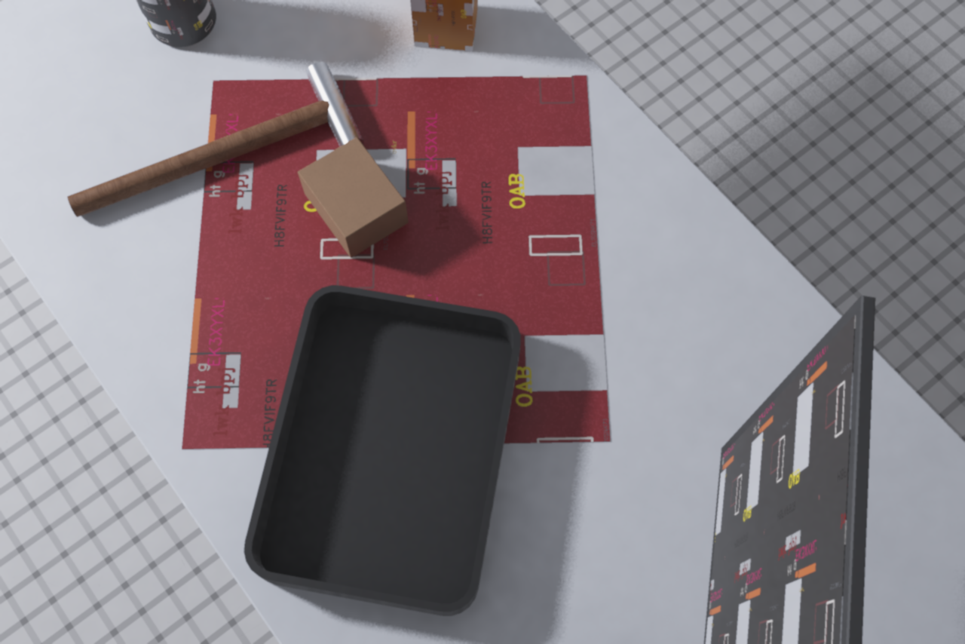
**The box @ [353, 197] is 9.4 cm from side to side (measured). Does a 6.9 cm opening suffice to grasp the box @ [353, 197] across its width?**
no

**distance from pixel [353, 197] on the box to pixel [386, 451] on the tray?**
around 31.3 cm

